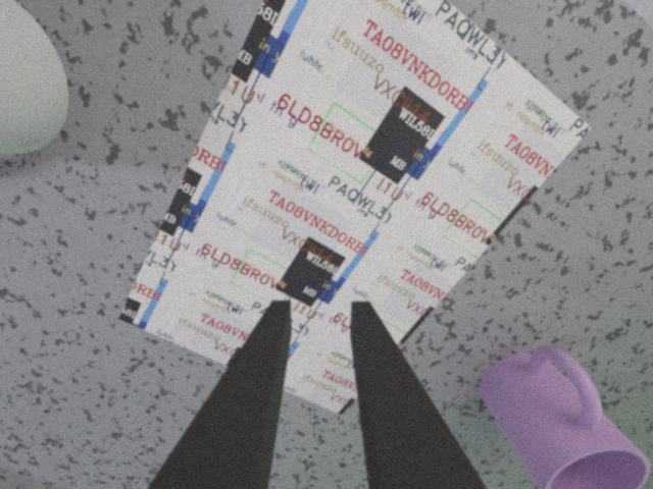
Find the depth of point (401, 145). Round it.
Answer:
~0.19 m.
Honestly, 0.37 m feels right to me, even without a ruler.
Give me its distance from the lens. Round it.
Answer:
~0.19 m.
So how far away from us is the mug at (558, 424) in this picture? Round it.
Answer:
~0.2 m.
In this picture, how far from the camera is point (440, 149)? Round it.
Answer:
~0.19 m.
